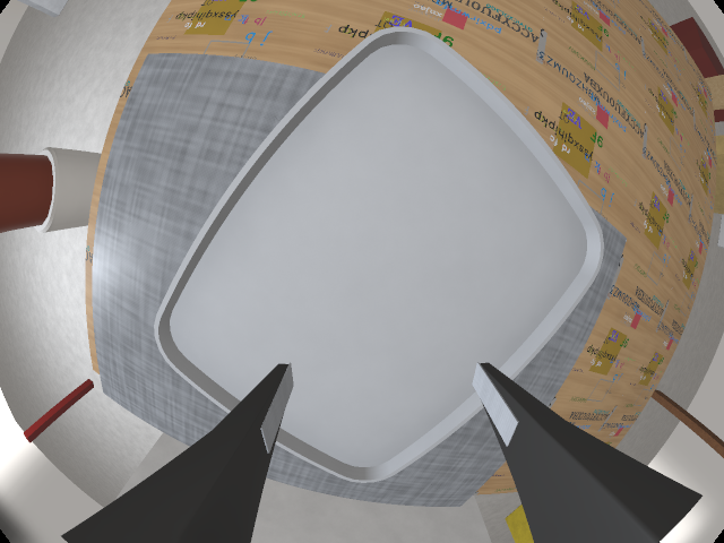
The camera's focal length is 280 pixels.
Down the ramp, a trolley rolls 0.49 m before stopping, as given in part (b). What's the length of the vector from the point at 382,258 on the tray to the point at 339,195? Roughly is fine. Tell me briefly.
I'd say 0.05 m.
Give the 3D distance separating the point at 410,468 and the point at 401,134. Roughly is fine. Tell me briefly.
Around 0.29 m.
